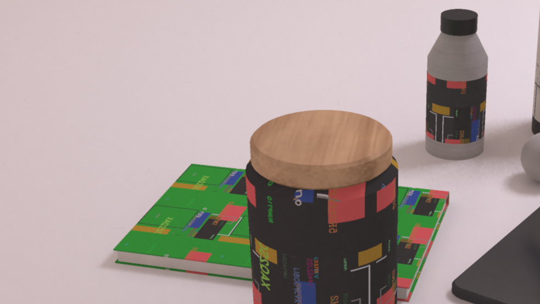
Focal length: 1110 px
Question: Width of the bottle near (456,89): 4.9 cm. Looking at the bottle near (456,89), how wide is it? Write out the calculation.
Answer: True size ≈ 4.9 cm (given)
Answer: 4.9 cm
